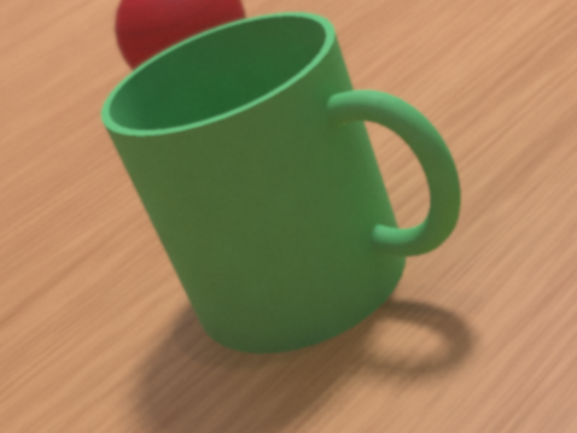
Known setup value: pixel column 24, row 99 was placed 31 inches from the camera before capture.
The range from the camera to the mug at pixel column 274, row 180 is 14 inches.
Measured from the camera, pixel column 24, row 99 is 31 inches away.
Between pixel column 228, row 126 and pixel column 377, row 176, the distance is 3 inches.
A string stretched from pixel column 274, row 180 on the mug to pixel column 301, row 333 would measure 3 inches.
